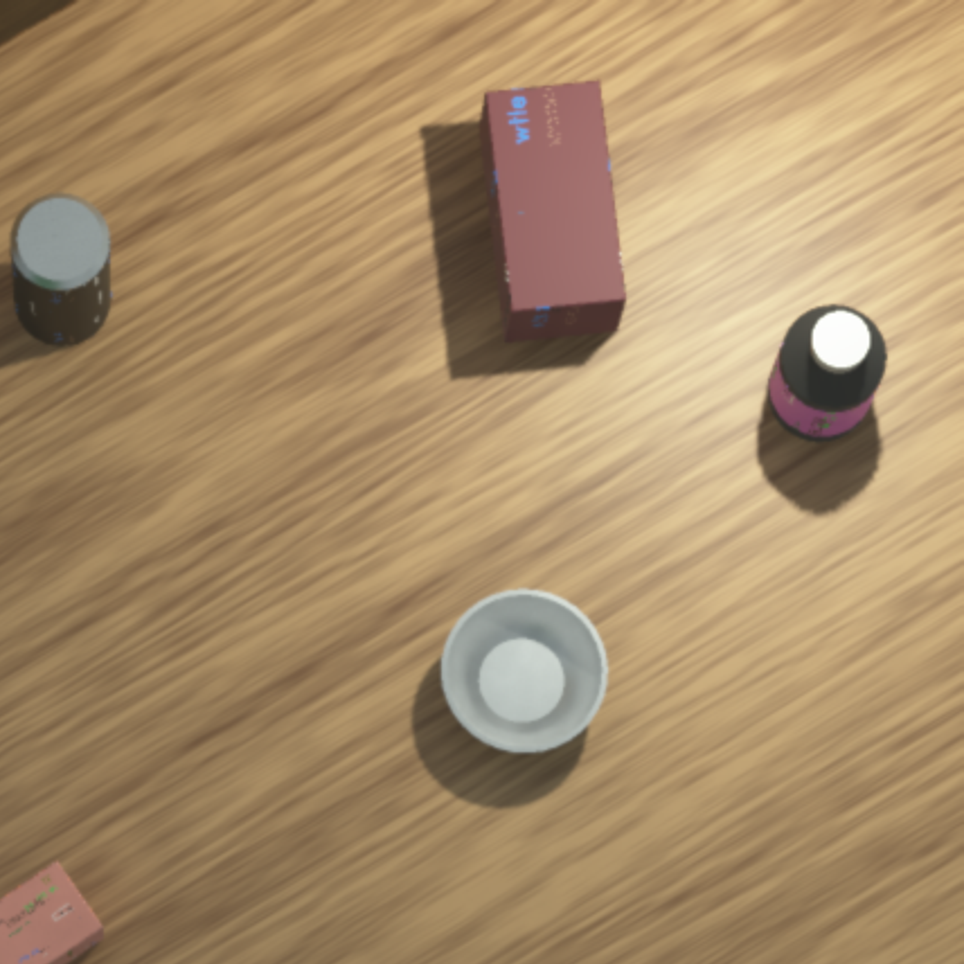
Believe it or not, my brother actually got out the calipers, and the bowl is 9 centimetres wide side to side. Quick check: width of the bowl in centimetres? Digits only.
9
